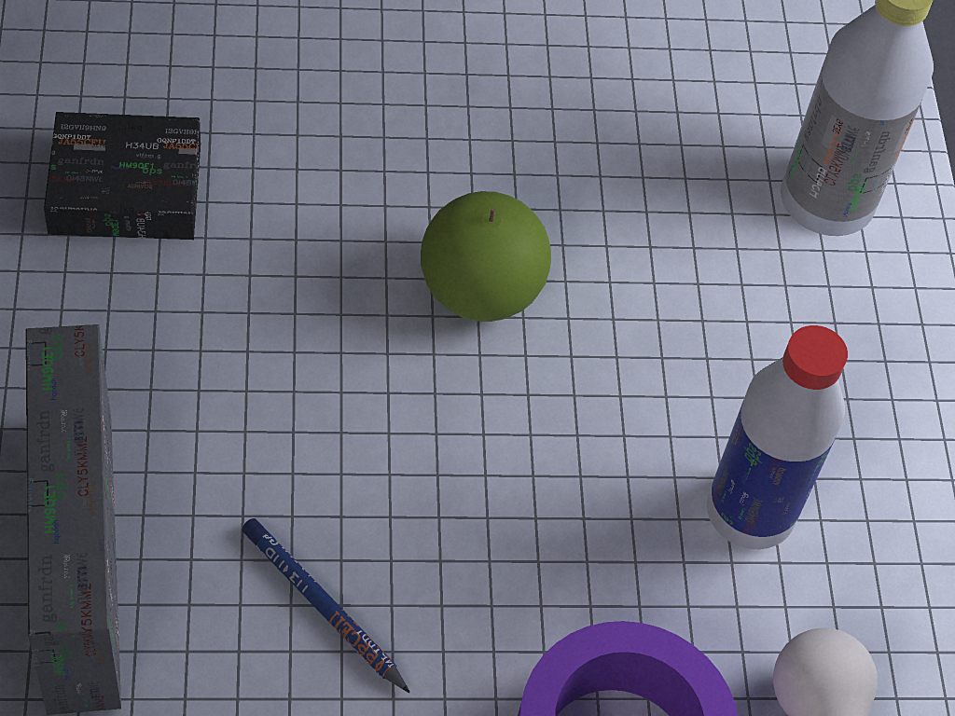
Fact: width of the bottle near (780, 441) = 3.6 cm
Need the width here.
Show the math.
True size = 3.6 cm (your figure)
There's nothing to calculate: the width is 3.6 cm.
